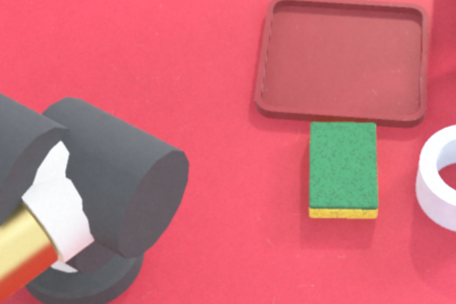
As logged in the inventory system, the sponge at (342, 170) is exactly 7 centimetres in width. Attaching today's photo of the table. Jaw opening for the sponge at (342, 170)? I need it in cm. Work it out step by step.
Physical size ≈ 7.0 cm (from the question)
So the width is 7.0 cm.
